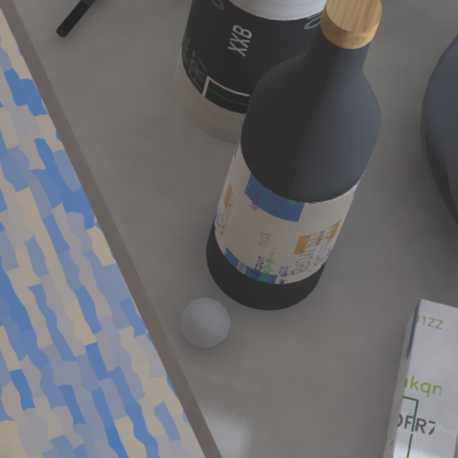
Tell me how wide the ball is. 0.03 m
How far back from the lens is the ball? 1.43 m
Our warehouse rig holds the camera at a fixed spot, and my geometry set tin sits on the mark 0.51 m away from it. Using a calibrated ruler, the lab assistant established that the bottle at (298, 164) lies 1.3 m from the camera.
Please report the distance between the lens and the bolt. 1.53 m
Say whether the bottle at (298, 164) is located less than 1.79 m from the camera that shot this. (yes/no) yes
